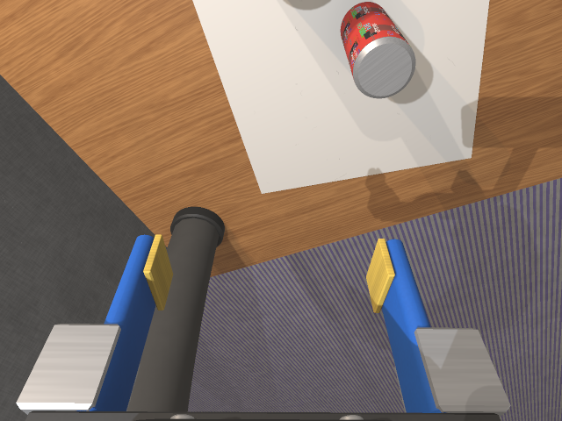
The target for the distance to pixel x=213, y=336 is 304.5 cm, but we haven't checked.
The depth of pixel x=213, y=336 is 223.5 cm.
